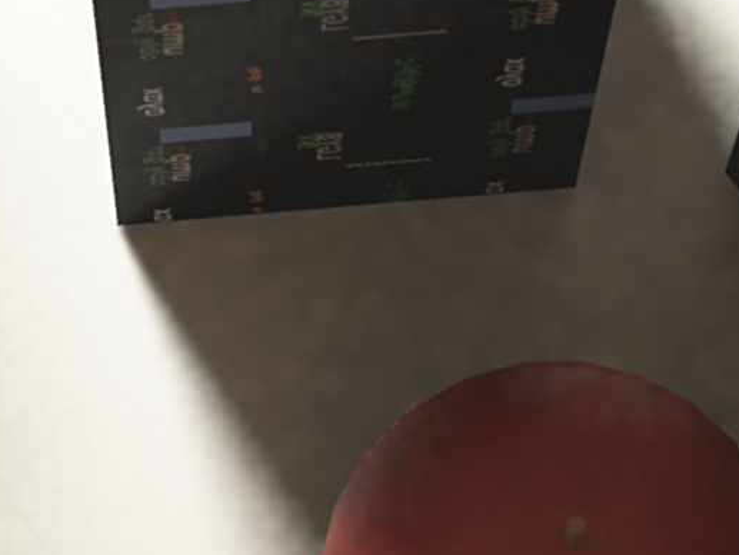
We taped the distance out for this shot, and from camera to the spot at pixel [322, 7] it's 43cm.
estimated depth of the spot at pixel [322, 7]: 43cm
